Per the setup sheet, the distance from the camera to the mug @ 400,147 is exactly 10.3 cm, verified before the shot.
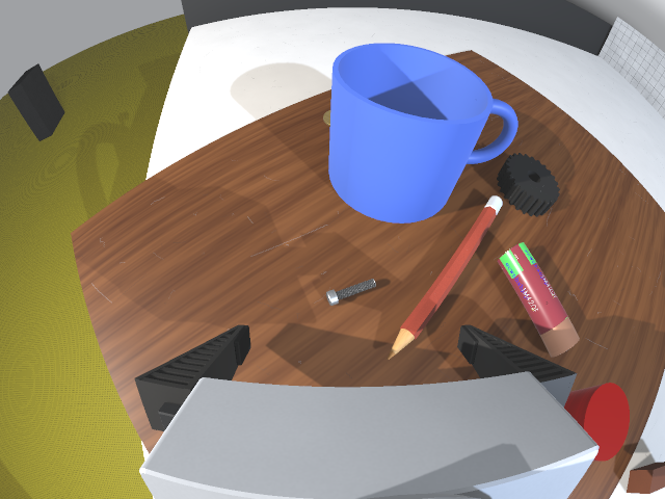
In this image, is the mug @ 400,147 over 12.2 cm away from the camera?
no

